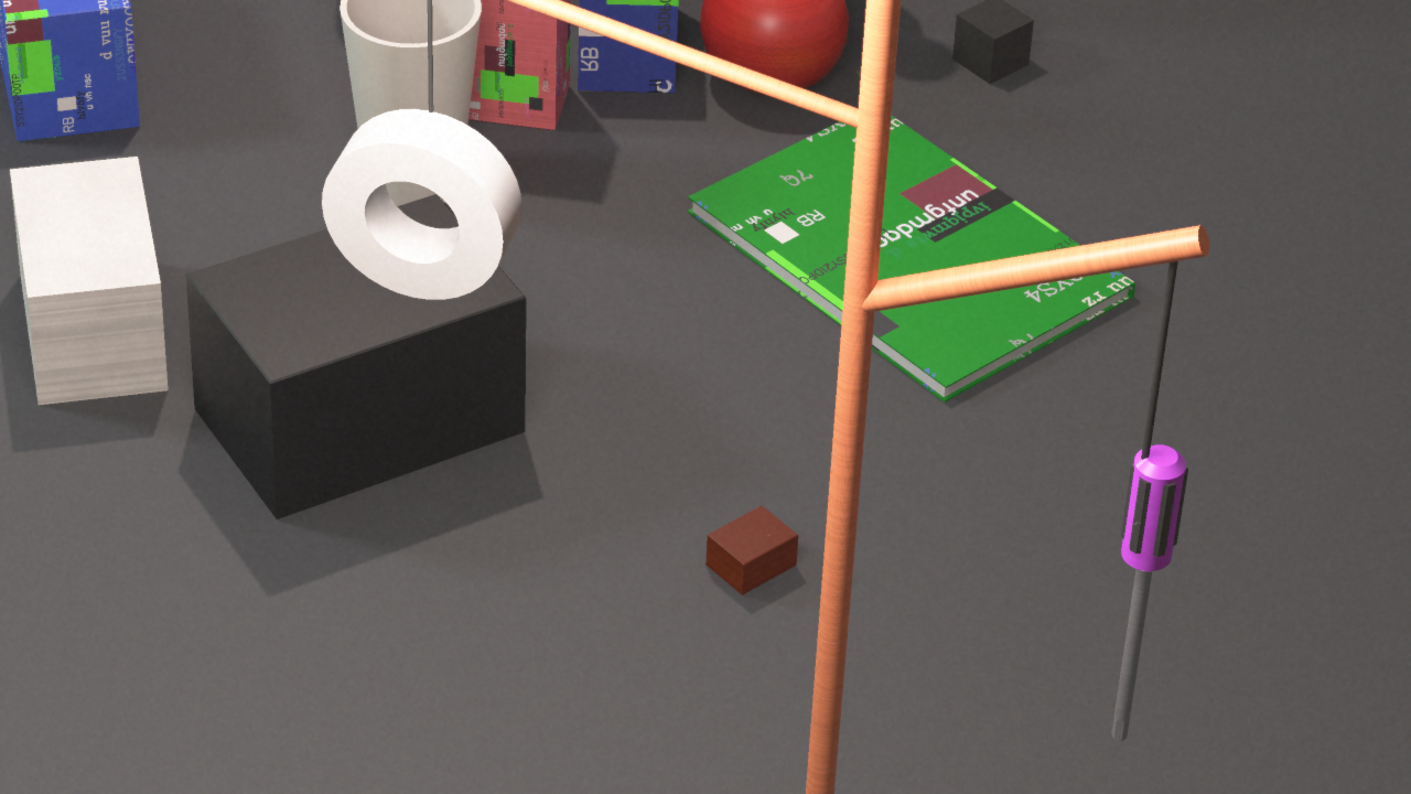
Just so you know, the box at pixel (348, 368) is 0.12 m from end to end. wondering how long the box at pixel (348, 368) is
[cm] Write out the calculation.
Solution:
True span = 12.0 cm (as stated)
There's nothing to calculate: the length is 12.0 cm.
